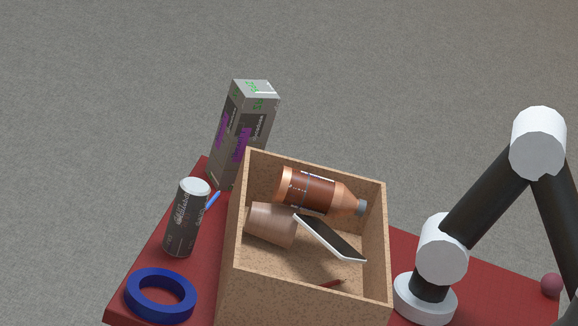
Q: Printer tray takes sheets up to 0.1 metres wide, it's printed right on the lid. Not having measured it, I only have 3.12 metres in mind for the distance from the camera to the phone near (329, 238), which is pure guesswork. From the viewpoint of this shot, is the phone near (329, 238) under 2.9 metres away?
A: yes
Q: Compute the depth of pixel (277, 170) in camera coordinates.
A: Estimated at 2.48 metres.
